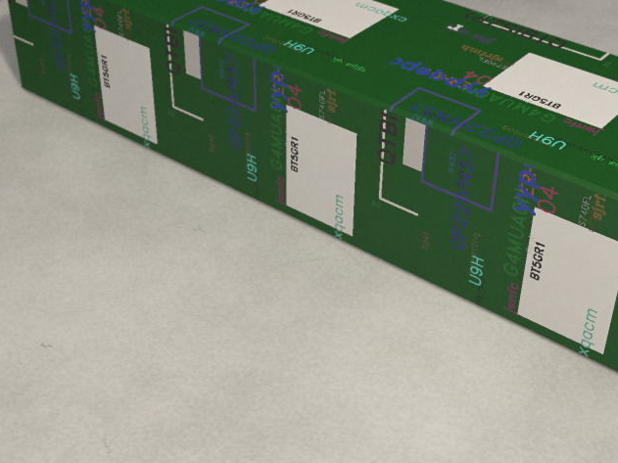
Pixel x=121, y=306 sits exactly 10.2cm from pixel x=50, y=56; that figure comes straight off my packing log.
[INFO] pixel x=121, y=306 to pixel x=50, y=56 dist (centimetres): 10.2
